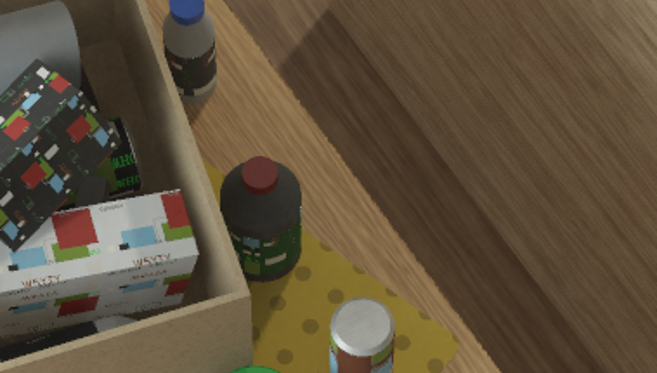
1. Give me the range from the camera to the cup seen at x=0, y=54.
Around 294 cm.
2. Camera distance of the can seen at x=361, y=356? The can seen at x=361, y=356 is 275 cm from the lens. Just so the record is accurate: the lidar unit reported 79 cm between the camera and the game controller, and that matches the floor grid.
The camera is 275 cm from the can seen at x=361, y=356.
